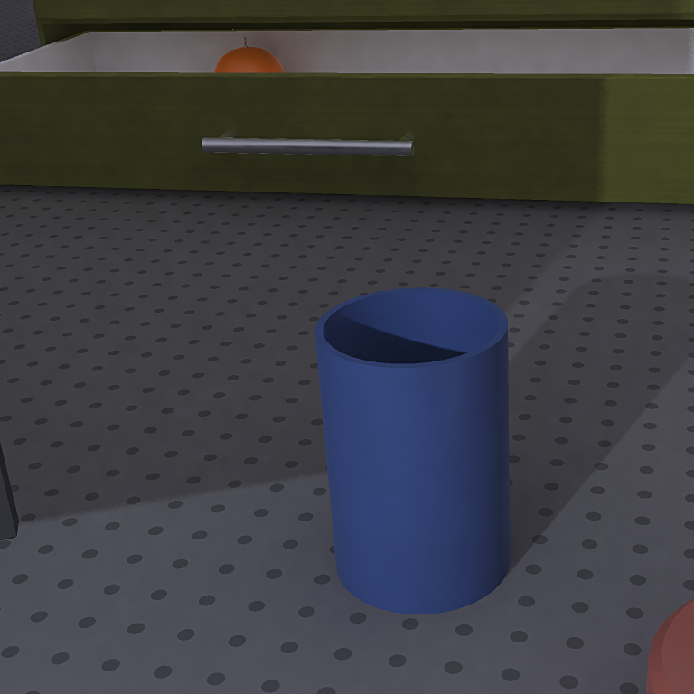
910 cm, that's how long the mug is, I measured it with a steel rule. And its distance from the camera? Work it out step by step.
910 cm can't be right, so I'll go by the picture.
Physical size ~ 12.4 cm
Endpoints: (410, 287), (417, 613)
Apparent size = sqrt((417 - 410)**2 + (613 - 287)**2) = 326 px
Focal length ~ 1110 px
Depth = focal length * physical size / apparent size = 1110 * 12.4 / 326 = 42.2 cm
